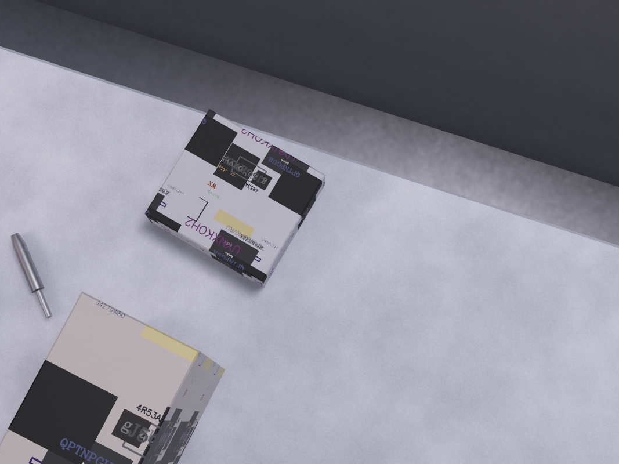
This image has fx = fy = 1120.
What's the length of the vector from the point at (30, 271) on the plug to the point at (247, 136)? 6 in
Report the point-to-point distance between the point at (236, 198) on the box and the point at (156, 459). 6.8 in
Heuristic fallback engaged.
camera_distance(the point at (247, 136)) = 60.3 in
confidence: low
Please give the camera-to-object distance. 25.9 in
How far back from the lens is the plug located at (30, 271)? 26.2 in
